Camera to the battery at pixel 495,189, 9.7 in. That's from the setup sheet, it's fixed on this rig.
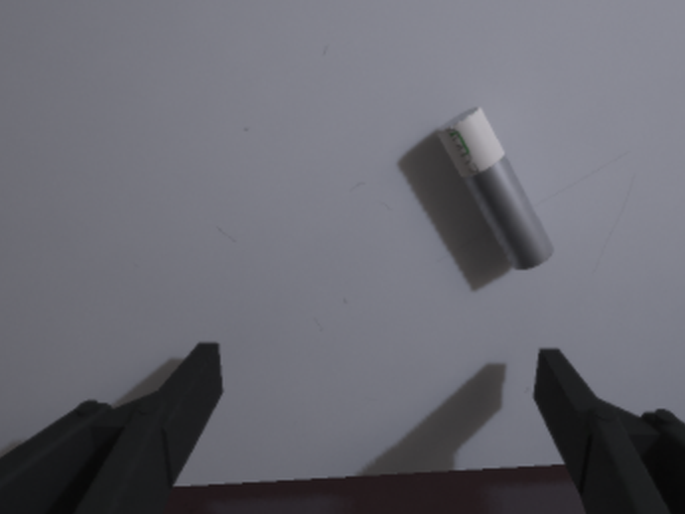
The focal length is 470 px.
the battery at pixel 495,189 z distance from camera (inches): 9.7
